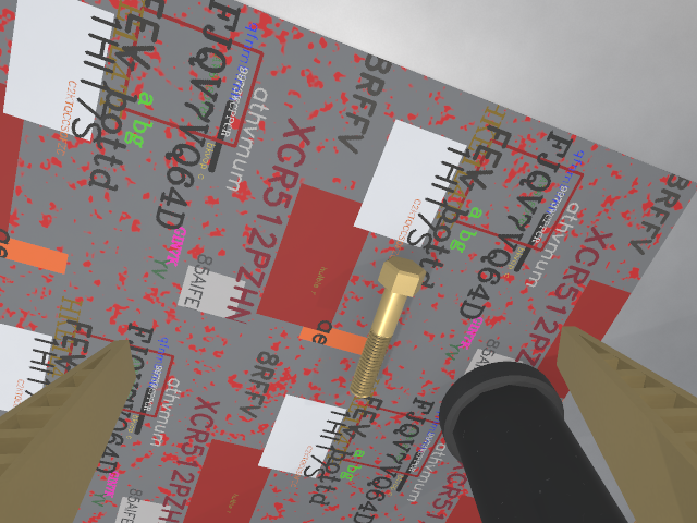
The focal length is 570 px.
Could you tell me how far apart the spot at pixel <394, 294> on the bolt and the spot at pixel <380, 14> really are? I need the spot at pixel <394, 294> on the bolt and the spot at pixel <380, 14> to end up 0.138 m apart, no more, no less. 0.164 m.
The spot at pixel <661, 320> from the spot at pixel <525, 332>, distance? 0.101 m.
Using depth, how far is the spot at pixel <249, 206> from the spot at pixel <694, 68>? 0.278 m.
